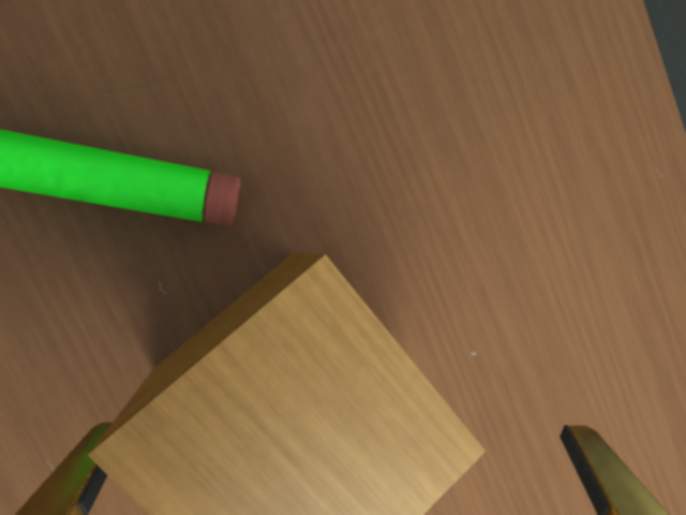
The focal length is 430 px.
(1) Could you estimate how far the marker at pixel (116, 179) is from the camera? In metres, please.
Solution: 0.115 m
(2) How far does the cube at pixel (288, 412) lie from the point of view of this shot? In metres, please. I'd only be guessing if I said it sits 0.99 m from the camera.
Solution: 0.085 m
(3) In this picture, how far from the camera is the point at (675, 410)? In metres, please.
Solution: 0.176 m
